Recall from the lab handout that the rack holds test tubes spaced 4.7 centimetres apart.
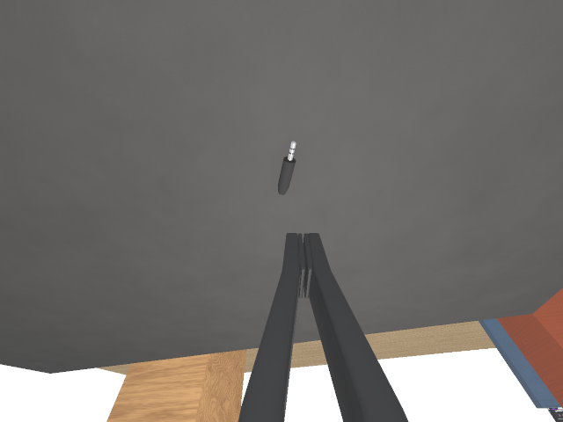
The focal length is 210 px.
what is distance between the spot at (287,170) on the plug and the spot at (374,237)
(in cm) They're about 13.2 centimetres apart.
